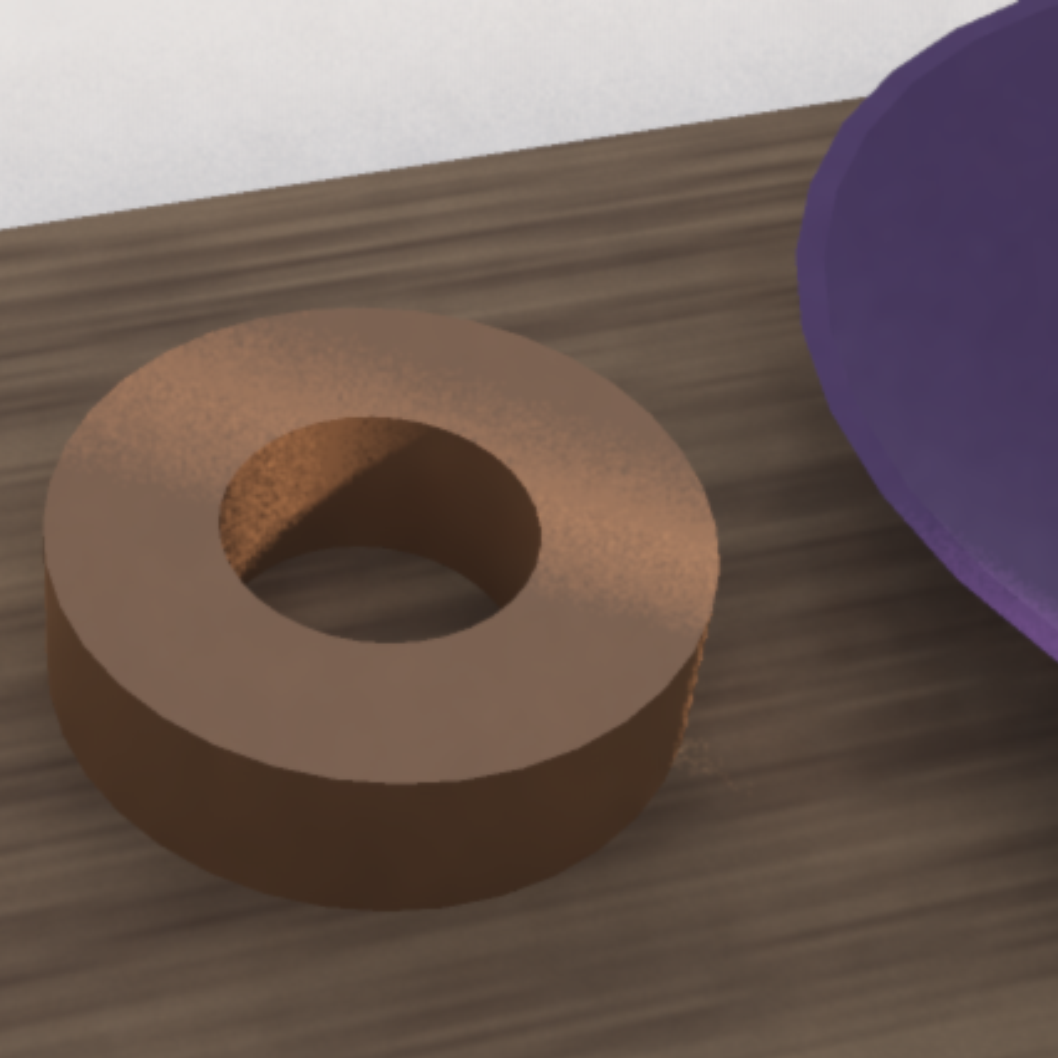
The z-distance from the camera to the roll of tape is 254 millimeters.
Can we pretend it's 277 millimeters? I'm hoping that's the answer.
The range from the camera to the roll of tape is 254 millimeters.
